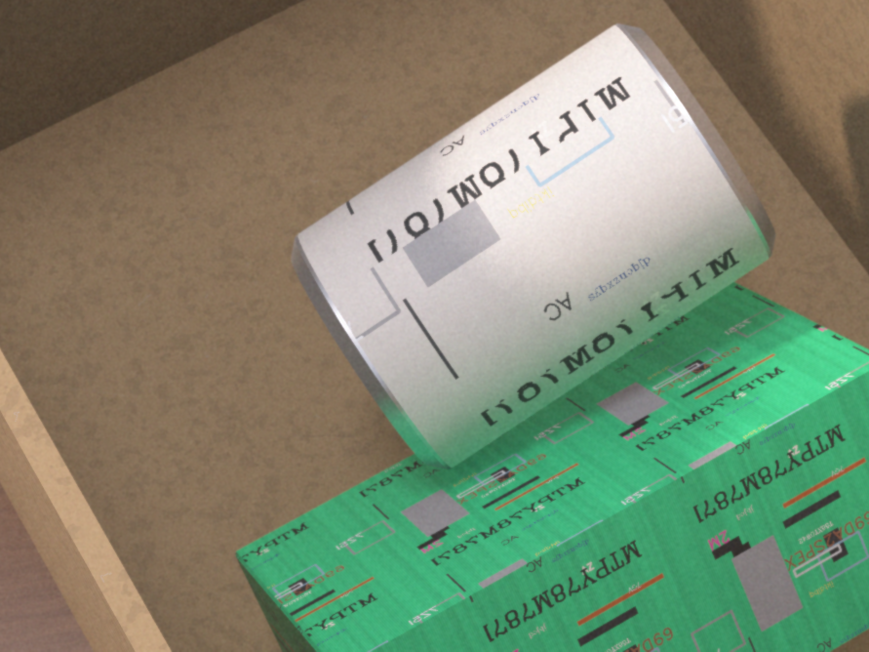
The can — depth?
0.695 meters
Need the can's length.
0.109 meters
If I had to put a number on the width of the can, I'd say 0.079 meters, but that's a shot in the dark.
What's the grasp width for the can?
0.073 meters
